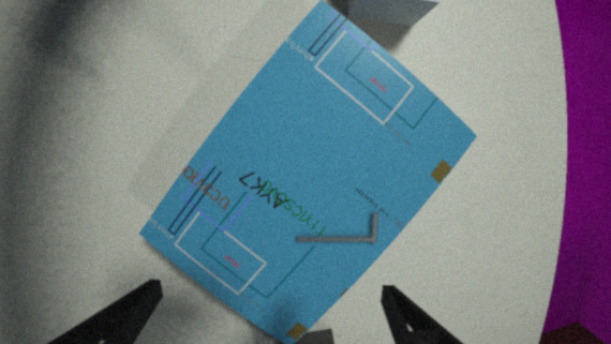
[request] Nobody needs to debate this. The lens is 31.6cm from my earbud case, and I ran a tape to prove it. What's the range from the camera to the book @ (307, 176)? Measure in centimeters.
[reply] 18.7cm
